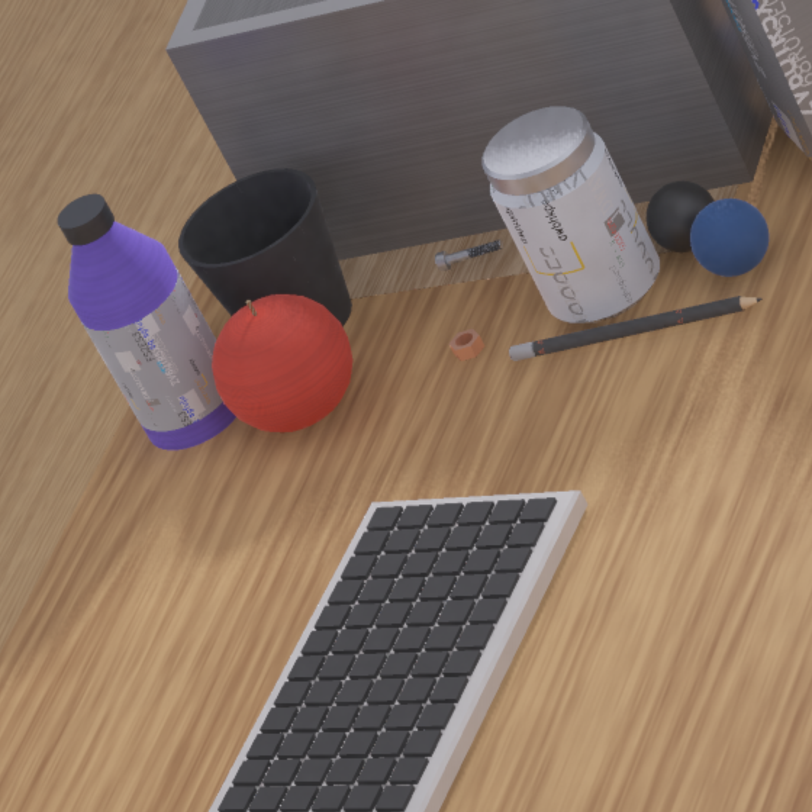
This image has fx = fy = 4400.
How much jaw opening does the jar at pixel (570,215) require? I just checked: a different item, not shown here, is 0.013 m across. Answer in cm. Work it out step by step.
Distance from the camera ≈ 240.8 cm
Endpoints: (515, 243), (624, 188)
Apparent size = √((624 - 515)² + (243 - 188)²) = 122 px
Real size = distance from the camera · apparent size / focal length = 240.8 · 122 / 4400 = 6.7 cm
